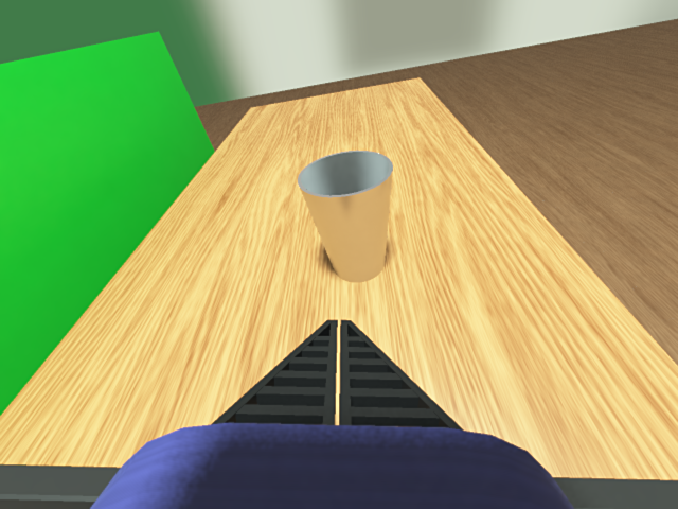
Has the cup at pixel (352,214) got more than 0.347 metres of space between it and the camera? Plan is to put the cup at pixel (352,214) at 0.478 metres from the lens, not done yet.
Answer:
Nope.
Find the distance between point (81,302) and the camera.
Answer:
0.504 metres.
